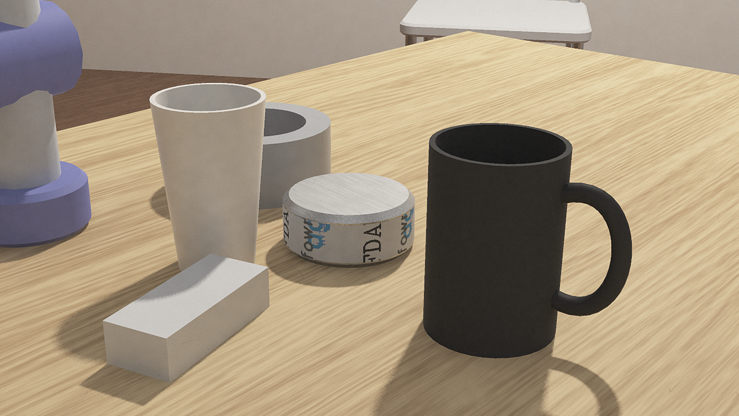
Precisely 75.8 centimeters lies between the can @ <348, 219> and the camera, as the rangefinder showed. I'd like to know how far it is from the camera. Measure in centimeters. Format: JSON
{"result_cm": 75.8}
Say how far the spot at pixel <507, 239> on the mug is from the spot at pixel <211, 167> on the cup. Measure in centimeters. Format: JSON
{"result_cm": 23.2}
